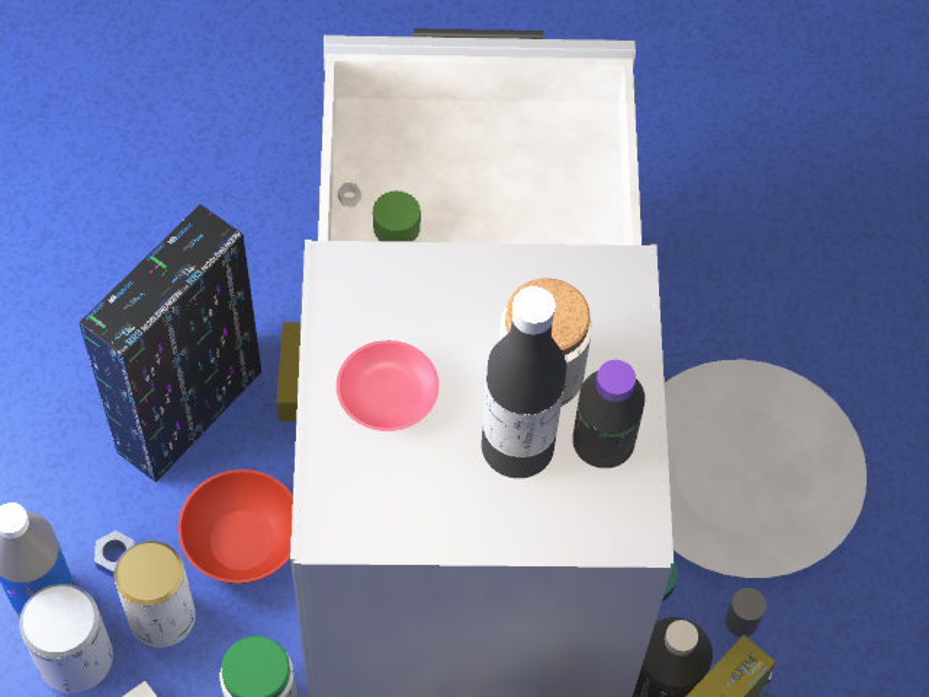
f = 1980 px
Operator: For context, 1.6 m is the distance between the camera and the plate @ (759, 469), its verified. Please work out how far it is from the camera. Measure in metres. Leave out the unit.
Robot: 1.6
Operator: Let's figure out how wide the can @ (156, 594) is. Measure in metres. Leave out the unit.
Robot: 0.05
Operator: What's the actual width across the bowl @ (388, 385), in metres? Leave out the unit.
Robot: 0.06
